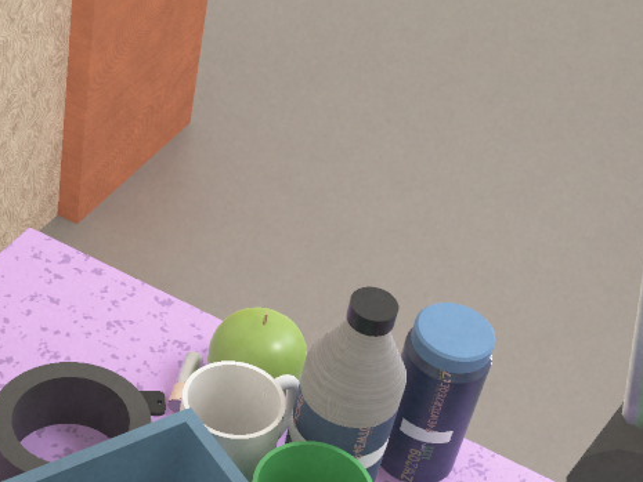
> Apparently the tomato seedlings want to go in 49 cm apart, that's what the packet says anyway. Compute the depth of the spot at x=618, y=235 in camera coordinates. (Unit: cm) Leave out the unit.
240.6
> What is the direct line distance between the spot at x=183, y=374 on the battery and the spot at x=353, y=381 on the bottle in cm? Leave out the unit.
19.9
